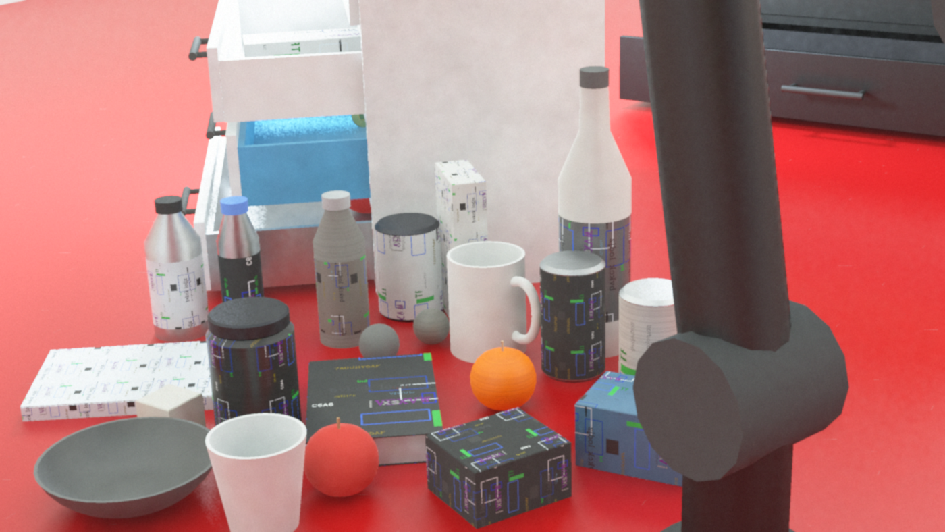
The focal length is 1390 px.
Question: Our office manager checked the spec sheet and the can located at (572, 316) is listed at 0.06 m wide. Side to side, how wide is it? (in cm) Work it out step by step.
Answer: True size ≈ 6.0 cm (given)
No estimate is needed, so the answer is 6.0 cm.
